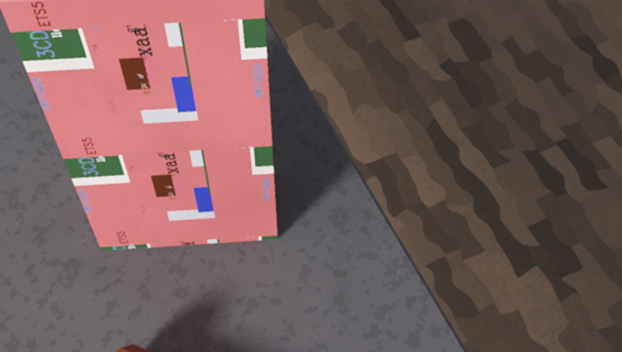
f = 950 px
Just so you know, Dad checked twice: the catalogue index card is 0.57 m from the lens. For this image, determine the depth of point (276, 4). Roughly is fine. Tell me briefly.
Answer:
Seen from the camera, point (276, 4) lies at a depth of 1.52 m.
